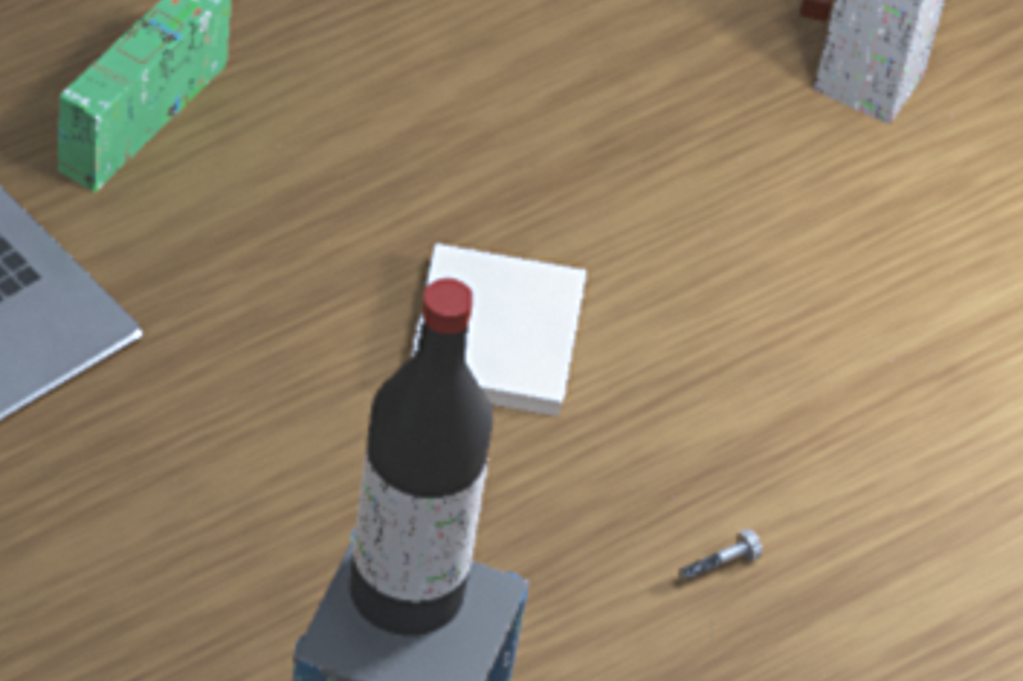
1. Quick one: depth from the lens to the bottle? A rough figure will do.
238 cm
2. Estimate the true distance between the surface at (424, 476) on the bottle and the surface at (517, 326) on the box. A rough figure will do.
70 cm
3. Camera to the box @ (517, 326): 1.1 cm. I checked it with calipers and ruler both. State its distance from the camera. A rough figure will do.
That 1.1 cm doesn't fit this picture. I'd estimate 306 cm.
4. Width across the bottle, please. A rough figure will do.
8 cm
